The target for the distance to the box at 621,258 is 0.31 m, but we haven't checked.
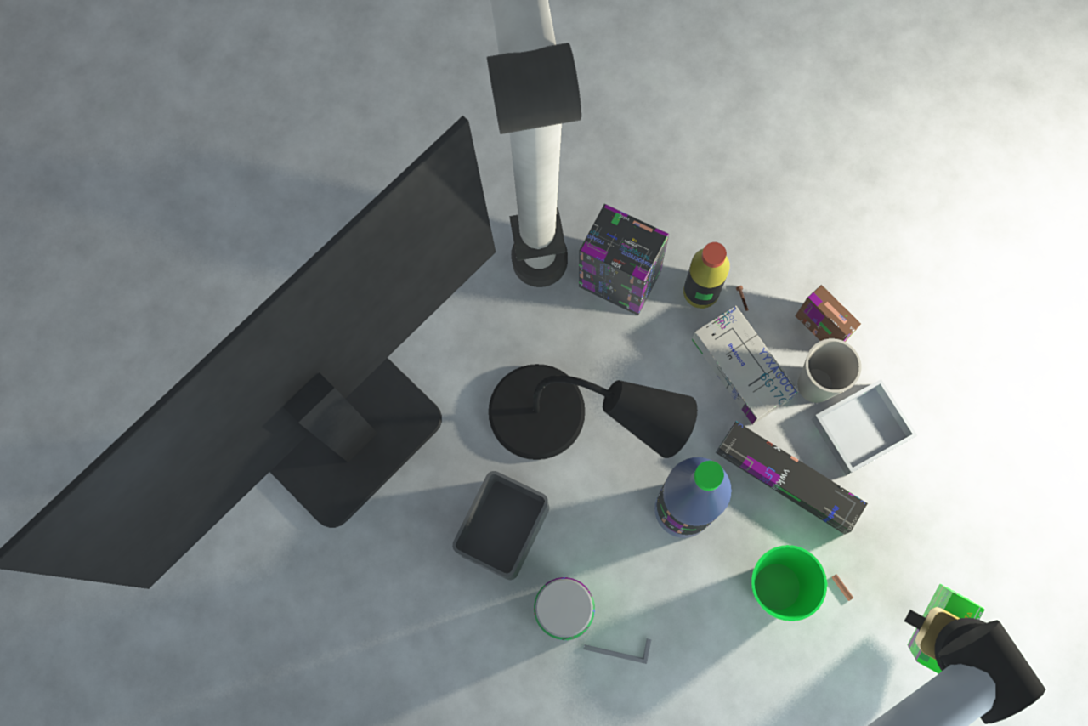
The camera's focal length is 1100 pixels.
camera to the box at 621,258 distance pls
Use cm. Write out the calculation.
Actual size ≈ 10.9 cm
Edge pixels: (584, 241), (658, 276)
Size in the image = √((658 - 584)² + (276 - 241)²) = 82 px
Depth = focal length × actual size / size in the image = 1100 × 10.9 / 82 = 146.2 cm
